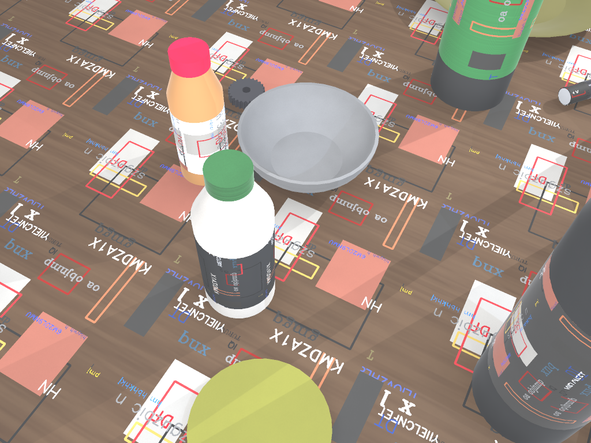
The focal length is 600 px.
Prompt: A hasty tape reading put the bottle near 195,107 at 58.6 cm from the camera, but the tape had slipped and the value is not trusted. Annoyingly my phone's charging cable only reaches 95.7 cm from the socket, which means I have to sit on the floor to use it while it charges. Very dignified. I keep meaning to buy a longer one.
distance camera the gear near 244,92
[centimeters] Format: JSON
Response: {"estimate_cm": 59.3}

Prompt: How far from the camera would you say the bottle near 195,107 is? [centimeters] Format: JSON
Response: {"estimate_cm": 45.1}

